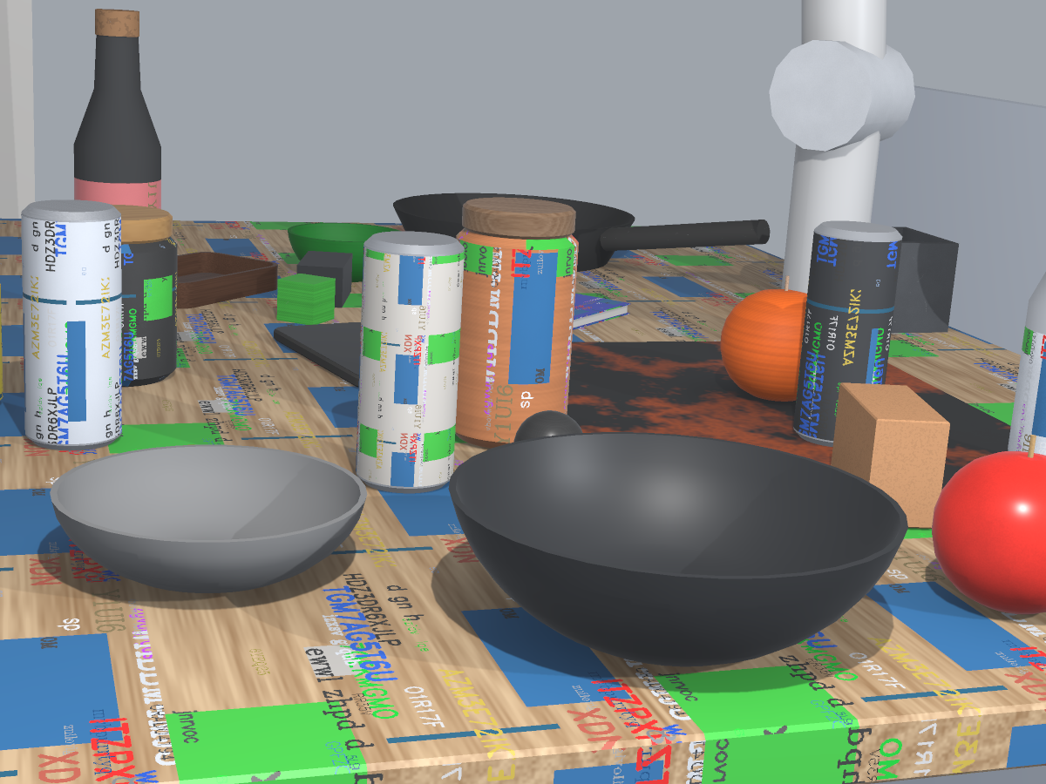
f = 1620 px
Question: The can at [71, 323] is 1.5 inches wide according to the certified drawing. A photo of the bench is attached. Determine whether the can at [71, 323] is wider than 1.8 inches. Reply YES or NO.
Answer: NO

